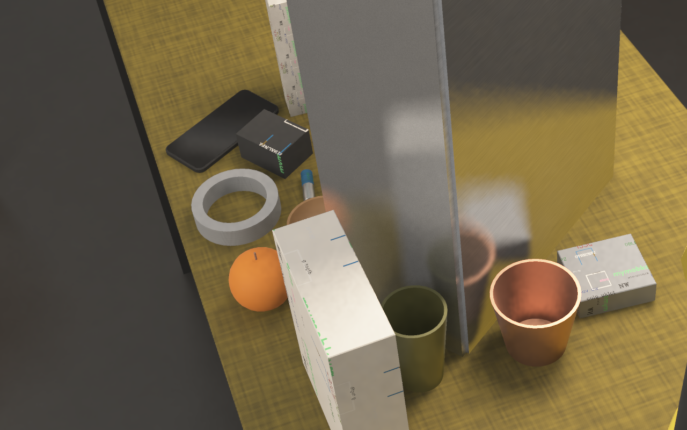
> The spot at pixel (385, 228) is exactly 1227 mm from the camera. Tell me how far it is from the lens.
1227 mm
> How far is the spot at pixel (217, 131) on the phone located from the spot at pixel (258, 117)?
~70 mm
